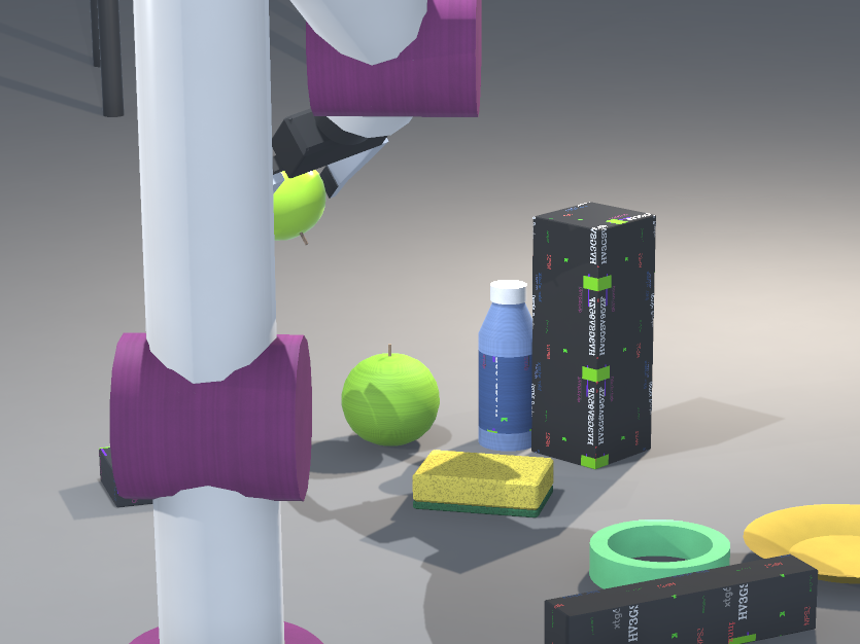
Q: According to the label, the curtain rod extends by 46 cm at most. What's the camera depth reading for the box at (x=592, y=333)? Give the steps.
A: Real size ≈ 9.7 cm
Endpoints: (533, 335), (652, 335)
Size in pixels = 652 − 533 = 119 px
Focal length ≈ 2610 px
Depth = focal length × real size / size in pixels = 2610 × 9.7 / 119 = 212.7 cm
